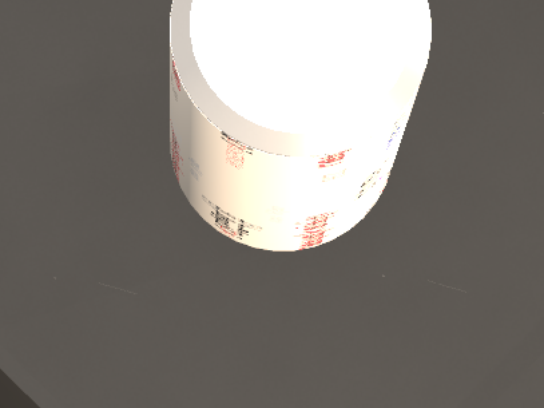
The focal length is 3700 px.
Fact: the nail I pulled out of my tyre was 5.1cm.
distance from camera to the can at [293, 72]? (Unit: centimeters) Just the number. 74.5
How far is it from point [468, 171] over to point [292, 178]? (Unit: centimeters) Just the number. 11.5
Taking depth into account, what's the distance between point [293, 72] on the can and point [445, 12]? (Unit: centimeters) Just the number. 14.6
